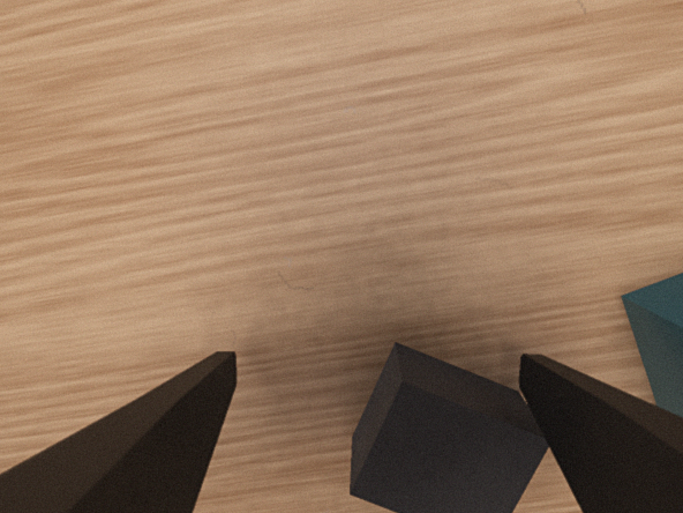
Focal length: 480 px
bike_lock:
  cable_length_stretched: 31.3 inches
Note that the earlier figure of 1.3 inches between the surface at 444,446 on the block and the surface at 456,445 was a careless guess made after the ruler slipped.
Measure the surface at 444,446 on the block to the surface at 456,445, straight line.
Roughly 0.1 inches.
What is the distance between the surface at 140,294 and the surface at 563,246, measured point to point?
approx 4.3 inches
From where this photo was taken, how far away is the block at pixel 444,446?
Depth: 4.1 inches.
